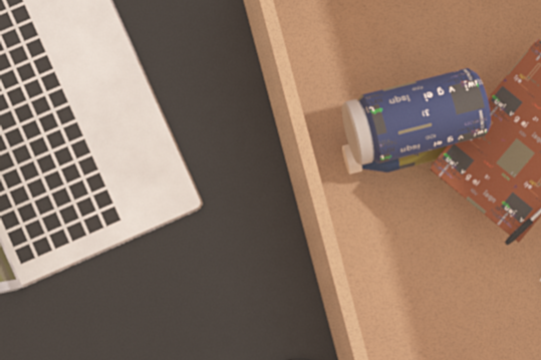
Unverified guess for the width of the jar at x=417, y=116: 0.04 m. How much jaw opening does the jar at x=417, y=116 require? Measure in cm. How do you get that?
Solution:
Depth ≈ 182.1 cm
Edge pixels: (408, 83), (425, 151)
Size in the image = √((425 − 408)² + (151 − 83)²) = 70 px
Focal length ≈ 1860 px
True size = depth × size in the image ÷ focal length = 182.1 × 70 ÷ 1860 = 6.9 cm
